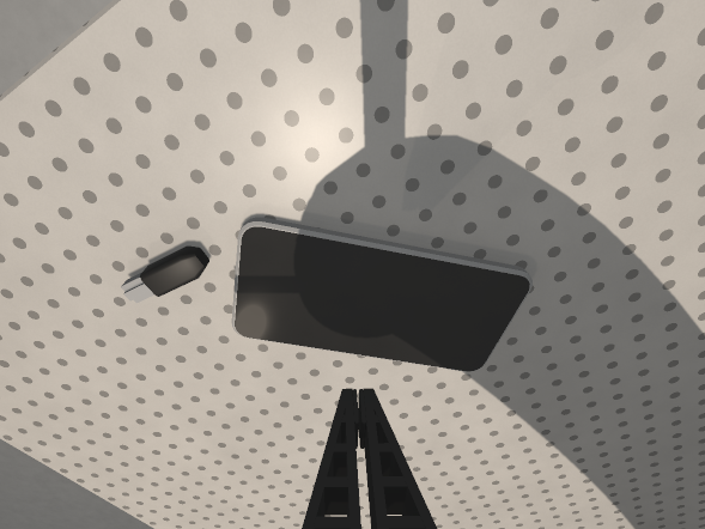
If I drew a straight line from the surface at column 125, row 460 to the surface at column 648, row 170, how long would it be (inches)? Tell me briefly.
Close to 14.9 inches.
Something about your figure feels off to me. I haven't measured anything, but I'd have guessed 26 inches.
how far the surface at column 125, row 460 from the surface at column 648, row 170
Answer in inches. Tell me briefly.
My estimate is 14.9 inches.
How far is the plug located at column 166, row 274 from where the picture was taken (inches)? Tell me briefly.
Somewhere near 6.8 inches.
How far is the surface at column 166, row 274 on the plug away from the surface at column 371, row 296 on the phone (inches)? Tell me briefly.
Just about 4 inches.
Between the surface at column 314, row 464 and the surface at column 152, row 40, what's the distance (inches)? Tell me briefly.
Straight line: 11.3 inches.
